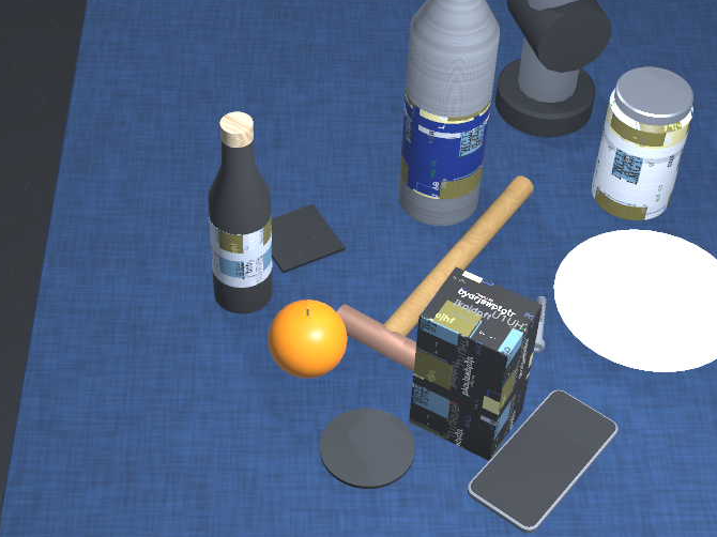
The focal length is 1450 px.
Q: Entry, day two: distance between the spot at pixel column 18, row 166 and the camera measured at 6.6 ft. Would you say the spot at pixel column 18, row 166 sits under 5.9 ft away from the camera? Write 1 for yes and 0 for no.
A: 0
